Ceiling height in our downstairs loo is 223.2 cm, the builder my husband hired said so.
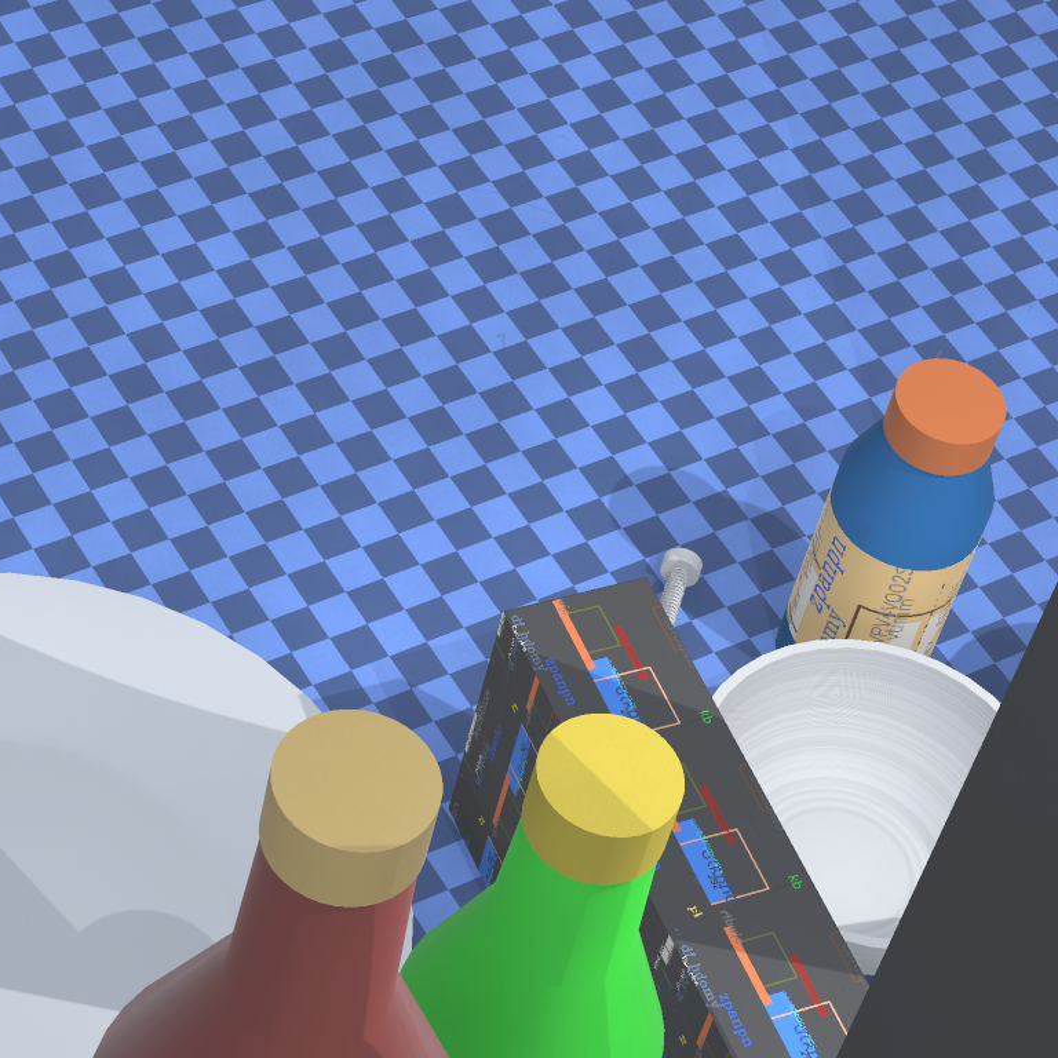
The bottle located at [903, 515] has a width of 4.2 cm.
